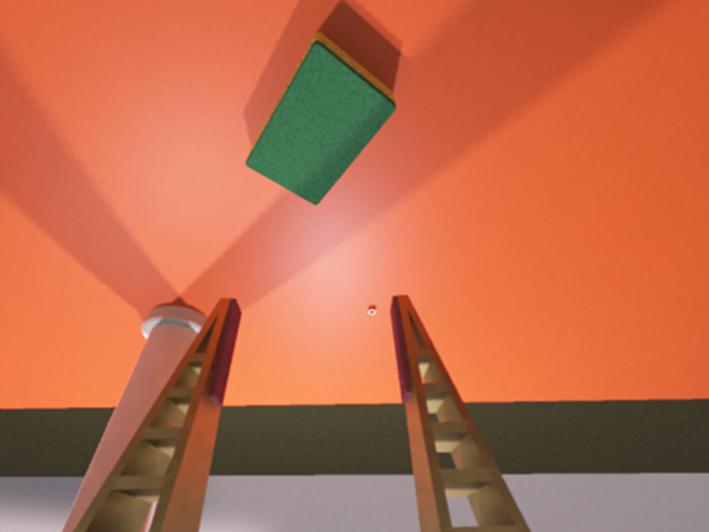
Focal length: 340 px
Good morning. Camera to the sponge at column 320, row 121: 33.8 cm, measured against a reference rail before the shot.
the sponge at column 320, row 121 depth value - 33.8 cm.
